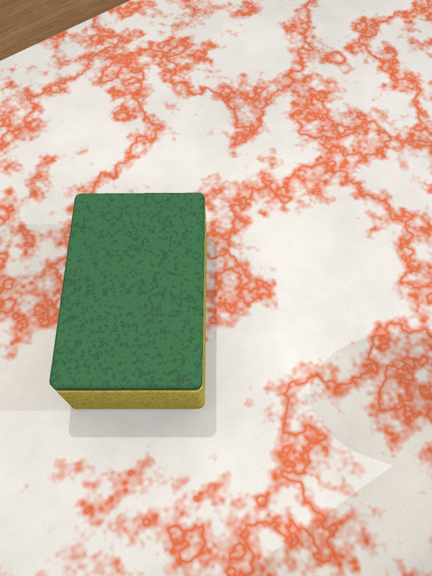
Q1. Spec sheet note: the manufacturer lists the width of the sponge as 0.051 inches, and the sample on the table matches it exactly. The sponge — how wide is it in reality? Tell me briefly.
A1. I think there's been a mix-up: it looks like 2.6 inches, not 0.051 inches.

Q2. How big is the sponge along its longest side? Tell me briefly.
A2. 4.2 inches end to end.

